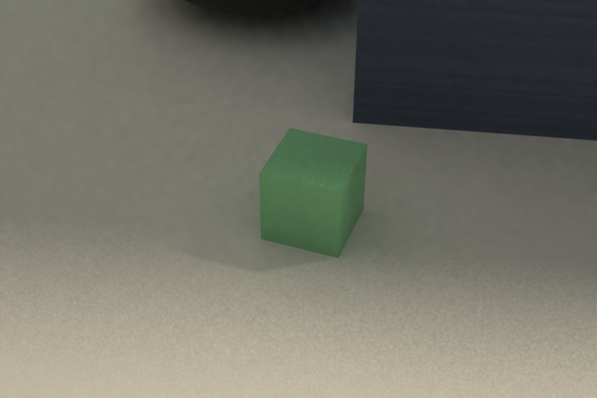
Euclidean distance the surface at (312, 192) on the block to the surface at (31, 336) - 95 mm.
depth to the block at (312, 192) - 314 mm.
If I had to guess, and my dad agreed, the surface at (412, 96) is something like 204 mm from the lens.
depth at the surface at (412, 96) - 378 mm.
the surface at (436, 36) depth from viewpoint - 361 mm.
